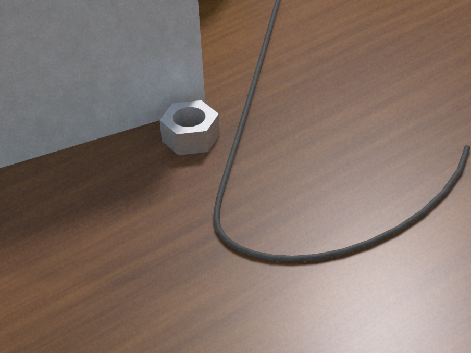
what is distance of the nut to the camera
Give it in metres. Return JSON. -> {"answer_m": 0.724}
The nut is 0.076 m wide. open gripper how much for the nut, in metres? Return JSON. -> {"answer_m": 0.076}
